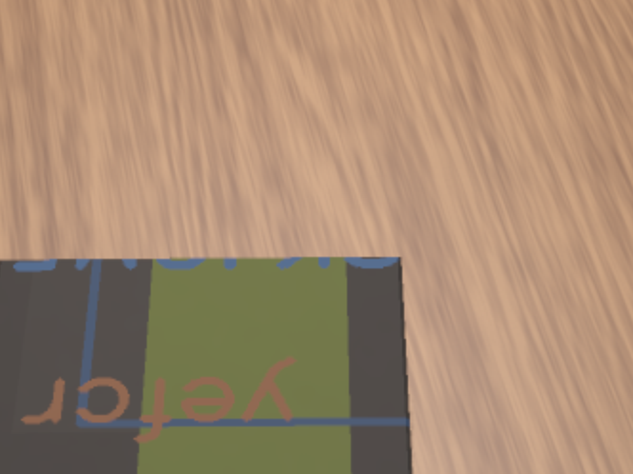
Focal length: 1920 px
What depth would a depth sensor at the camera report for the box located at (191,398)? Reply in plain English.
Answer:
The distance from the camera to the box located at (191,398) is 370mm.
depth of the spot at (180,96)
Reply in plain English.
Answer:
The scene depth at the spot at (180,96) is 474mm.
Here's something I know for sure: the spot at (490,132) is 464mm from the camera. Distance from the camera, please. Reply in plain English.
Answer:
Measured from the camera, the spot at (490,132) is 464mm away.
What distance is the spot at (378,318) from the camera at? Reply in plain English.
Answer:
The spot at (378,318) has a depth from the camera of 385mm.
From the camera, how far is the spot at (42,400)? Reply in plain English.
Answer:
The spot at (42,400) has a depth from the camera of 370mm.
